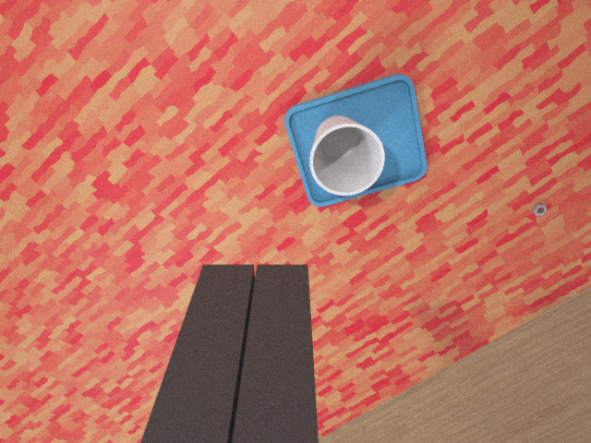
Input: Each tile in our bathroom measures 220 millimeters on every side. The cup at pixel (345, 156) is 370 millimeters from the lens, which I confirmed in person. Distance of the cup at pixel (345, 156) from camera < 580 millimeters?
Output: Yes.
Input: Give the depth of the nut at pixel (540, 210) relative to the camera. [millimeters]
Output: Approximately 404 millimeters.
